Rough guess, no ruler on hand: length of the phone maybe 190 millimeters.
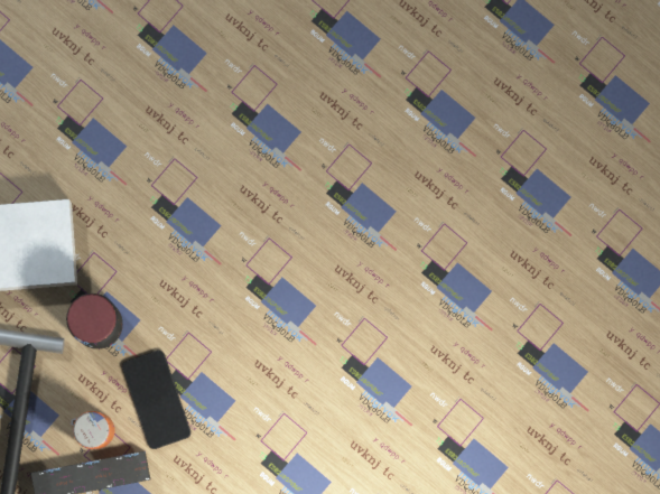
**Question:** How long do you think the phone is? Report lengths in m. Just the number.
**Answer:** 0.15

